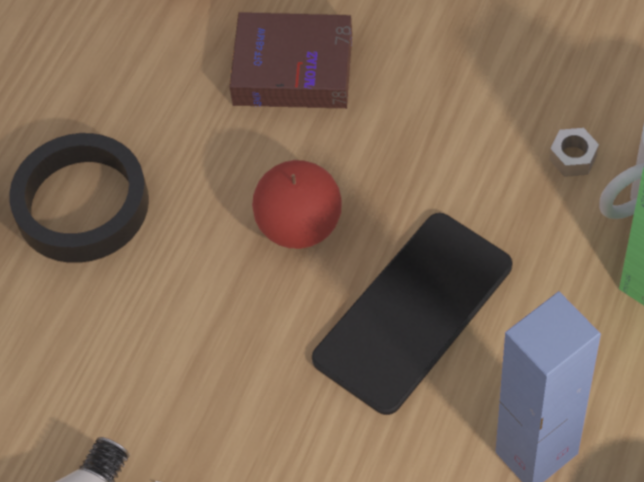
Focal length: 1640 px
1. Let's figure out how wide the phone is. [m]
The phone: about 0.075 metres.
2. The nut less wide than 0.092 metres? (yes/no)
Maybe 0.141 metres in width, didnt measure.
Yes
